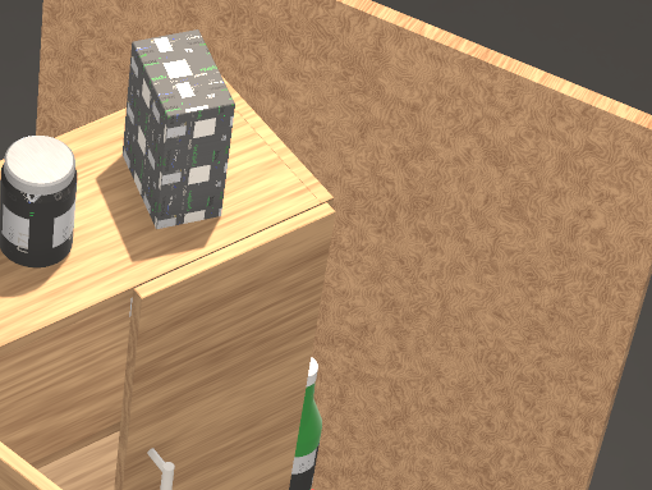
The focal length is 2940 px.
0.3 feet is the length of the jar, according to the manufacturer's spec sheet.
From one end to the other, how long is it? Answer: It's 0.3 feet long.
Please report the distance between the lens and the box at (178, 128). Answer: Depth: 6.5 feet.
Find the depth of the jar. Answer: The camera is 6.4 feet from the jar.
